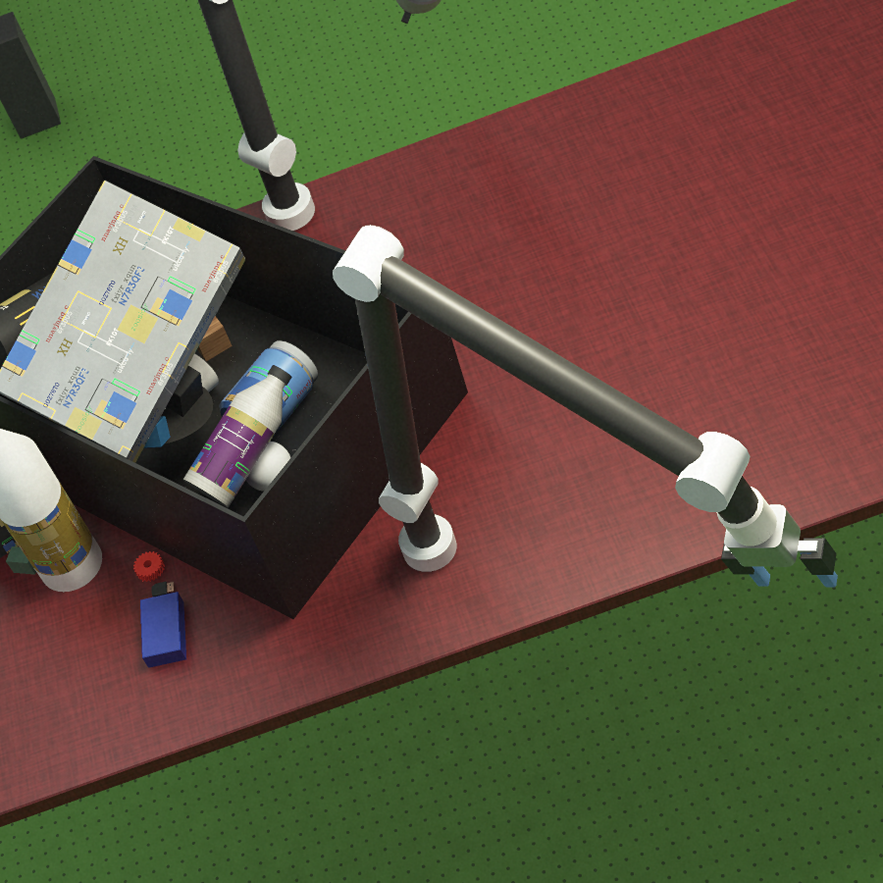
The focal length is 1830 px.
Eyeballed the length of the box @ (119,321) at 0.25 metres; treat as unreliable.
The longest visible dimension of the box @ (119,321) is 0.3 metres.
